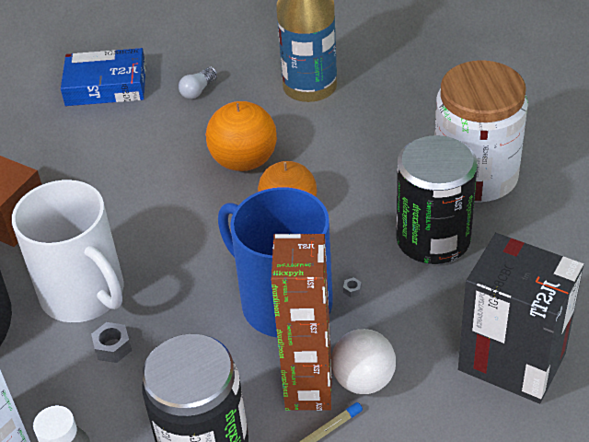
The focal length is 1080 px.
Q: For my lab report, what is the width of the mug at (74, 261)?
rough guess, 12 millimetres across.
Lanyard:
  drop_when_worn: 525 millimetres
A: I'd say 81 millimetres.
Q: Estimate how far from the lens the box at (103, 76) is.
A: Close to 1255 millimetres.
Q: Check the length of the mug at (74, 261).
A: Approximately 136 millimetres.
